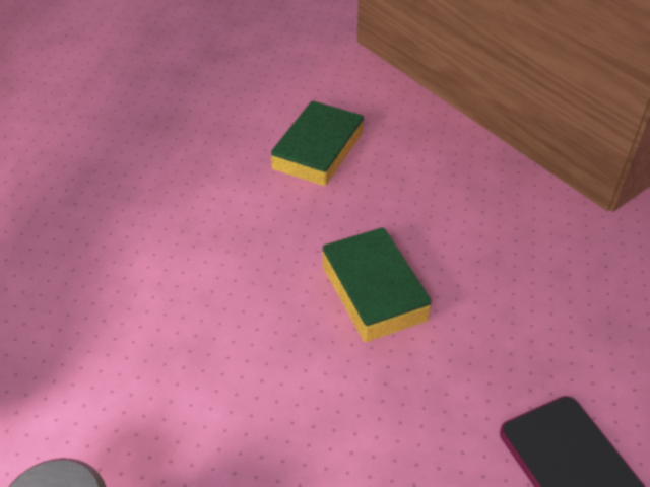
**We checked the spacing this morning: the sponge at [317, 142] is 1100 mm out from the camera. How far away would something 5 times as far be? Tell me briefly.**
That comes to 5500 mm.

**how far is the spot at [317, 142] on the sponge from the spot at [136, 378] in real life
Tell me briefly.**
It comes to 416 mm.

